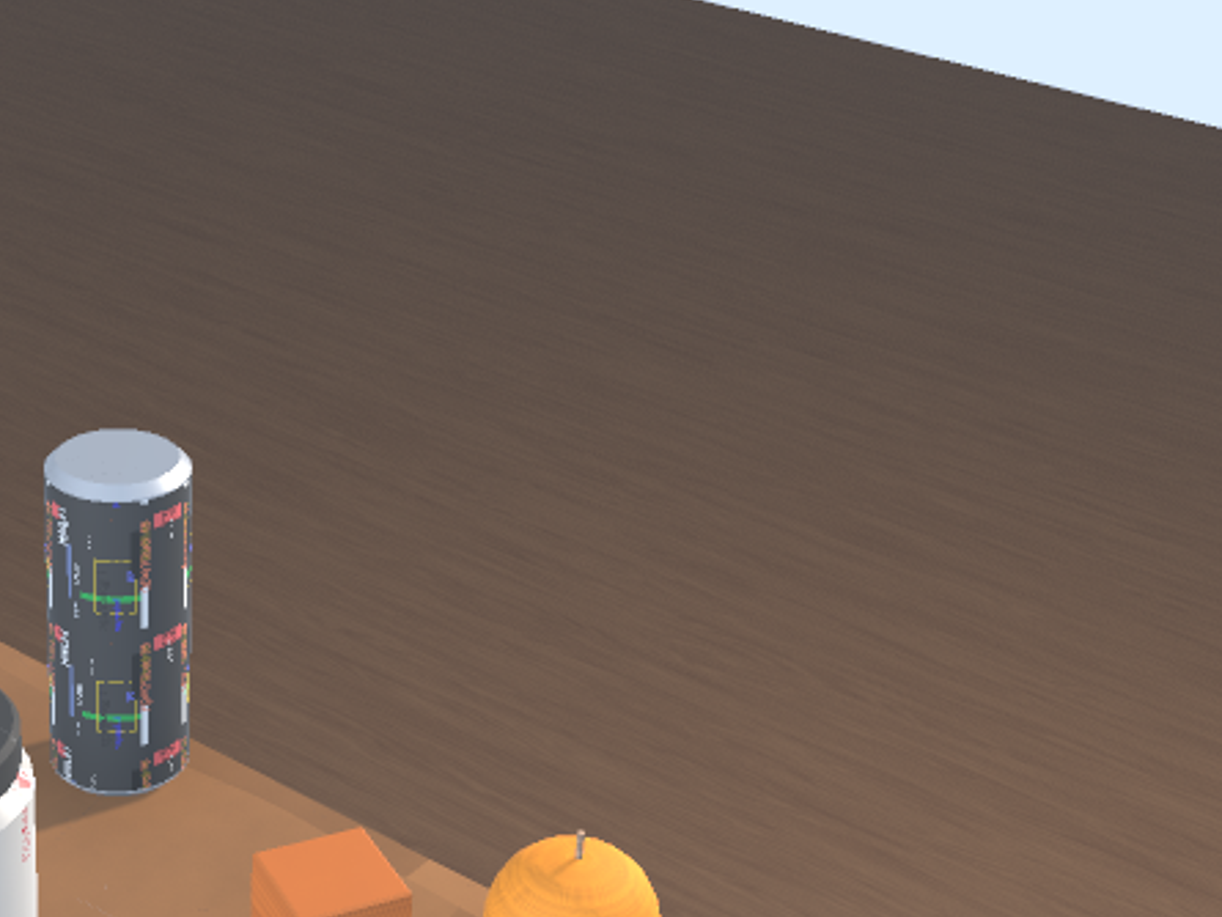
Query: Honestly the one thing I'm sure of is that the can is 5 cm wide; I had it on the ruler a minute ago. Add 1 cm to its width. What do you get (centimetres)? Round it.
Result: 6 cm
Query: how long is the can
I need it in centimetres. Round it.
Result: 14 cm
